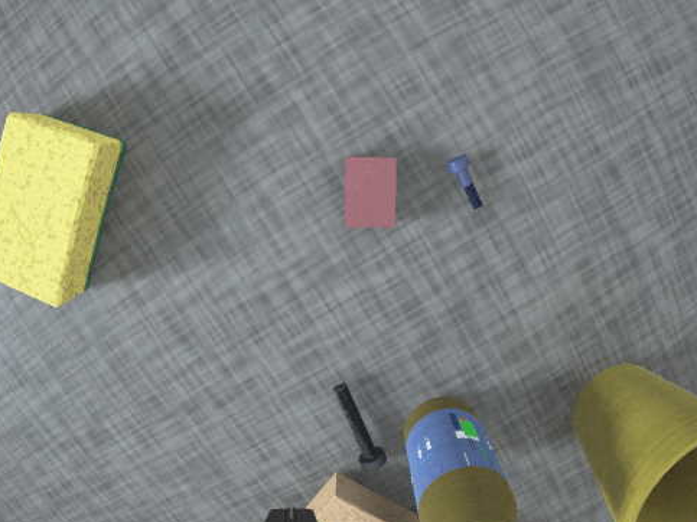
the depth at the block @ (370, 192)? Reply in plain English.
The depth is 25.3 cm.

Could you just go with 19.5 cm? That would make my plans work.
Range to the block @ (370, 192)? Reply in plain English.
25.3 cm from the camera.

